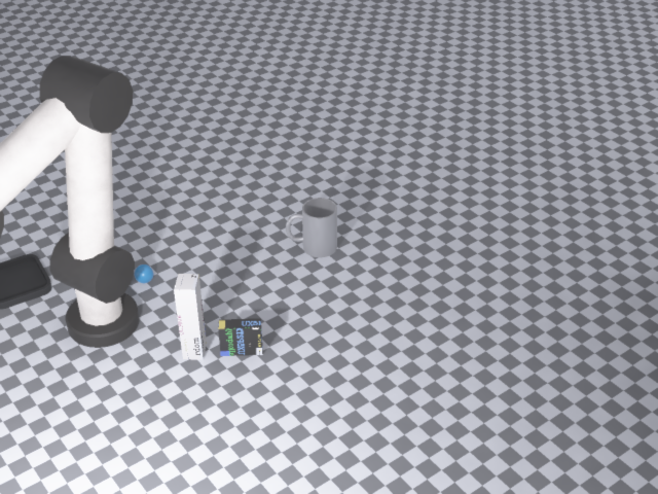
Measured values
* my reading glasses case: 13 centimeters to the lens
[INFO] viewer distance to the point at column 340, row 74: 279 centimeters.
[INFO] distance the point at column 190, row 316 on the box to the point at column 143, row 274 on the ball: 27 centimeters.
